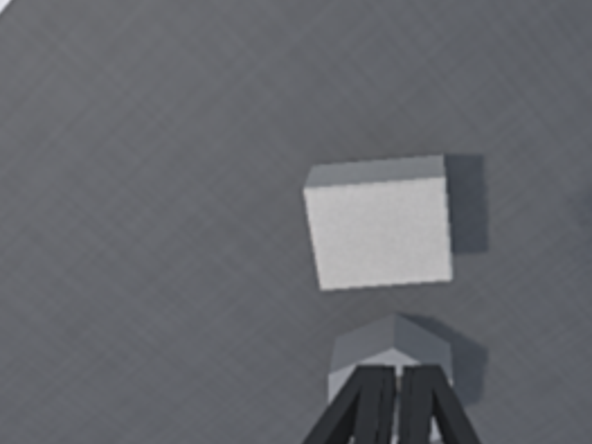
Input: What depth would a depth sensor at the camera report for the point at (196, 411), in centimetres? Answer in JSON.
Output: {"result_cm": 21}
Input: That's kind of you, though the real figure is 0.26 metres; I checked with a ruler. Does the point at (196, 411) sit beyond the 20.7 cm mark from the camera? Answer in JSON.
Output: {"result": true}
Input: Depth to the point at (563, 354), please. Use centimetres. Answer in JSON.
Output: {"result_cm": 22.5}
